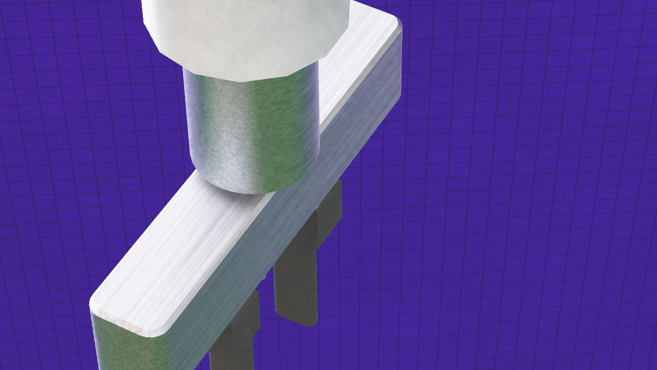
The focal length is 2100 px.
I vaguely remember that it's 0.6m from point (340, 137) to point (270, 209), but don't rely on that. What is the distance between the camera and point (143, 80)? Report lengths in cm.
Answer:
Approximately 95.8 centimeters.
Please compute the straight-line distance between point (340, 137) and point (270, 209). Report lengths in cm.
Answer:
It comes to 4.5 centimeters.
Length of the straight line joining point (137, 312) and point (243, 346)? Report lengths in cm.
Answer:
I'd say 7.1 centimeters.
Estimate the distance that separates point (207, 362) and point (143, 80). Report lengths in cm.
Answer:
Approximately 21.9 centimeters.
